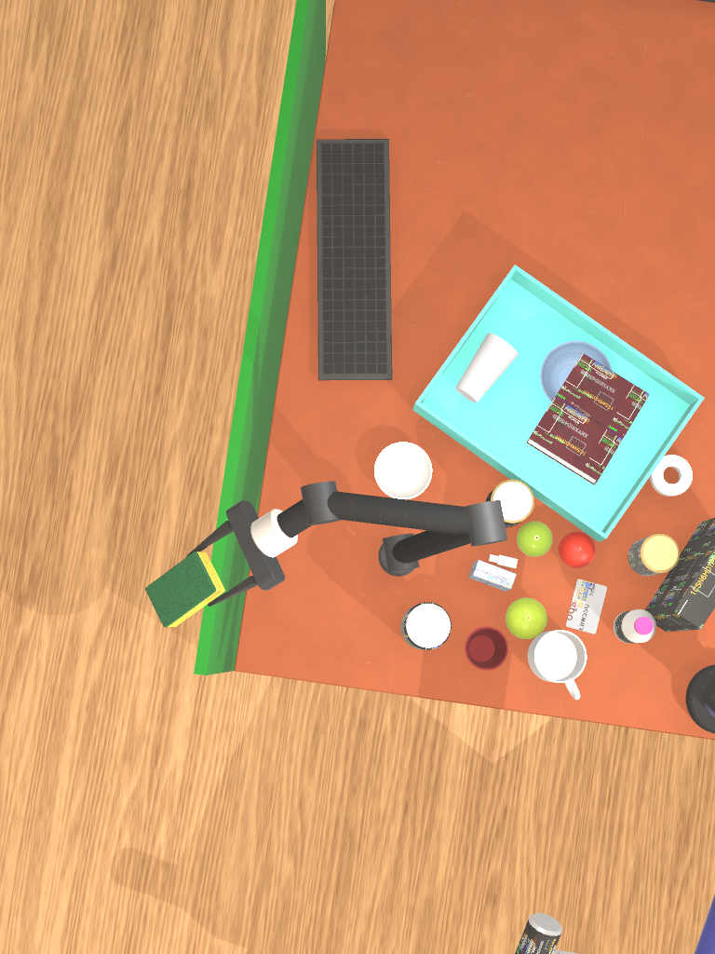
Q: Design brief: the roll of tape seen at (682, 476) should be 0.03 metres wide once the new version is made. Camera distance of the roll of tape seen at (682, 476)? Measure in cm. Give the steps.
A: True size ≈ 6.5 cm
Edge pixels: (657, 466), (688, 487)
Apparent size = sqrt((688 - 657)^2 + (487 - 466)^2) = 37 px
Focal length ≈ 1640 px
Distance = focal length * true size / apparent size = 1640 * 6.5 / 37 = 288.1 cm
